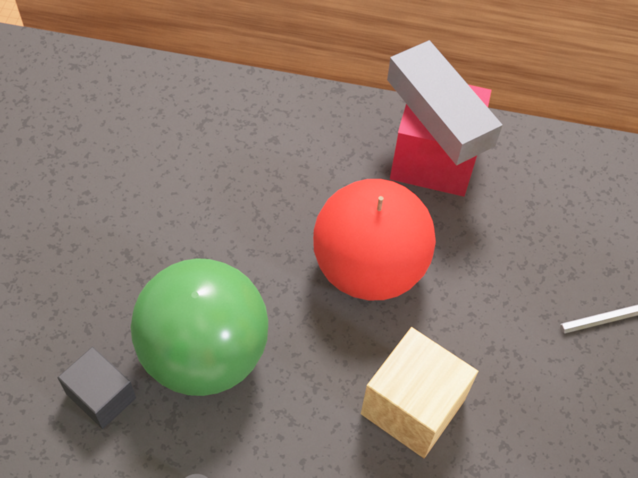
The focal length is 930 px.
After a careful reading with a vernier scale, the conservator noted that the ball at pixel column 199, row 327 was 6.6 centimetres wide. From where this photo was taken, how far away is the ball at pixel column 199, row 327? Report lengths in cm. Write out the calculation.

True size ≈ 6.6 cm (as stated)
Edges: (151, 375), (248, 278)
Size in the image = √((248 − 151)² + (375 − 278)²) = 137 px
Distance from the camera = focal length × true size ÷ size in the image = 930 × 6.6 ÷ 137 = 44.8 cm
